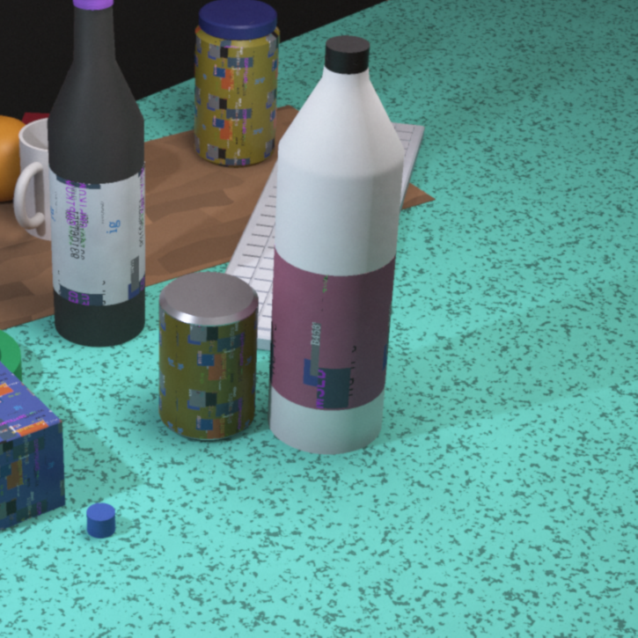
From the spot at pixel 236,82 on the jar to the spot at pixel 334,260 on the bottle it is 47.3 centimetres.
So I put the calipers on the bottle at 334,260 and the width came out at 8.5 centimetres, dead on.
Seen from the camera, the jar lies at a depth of 160.9 centimetres.
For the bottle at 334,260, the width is 8.5 centimetres.
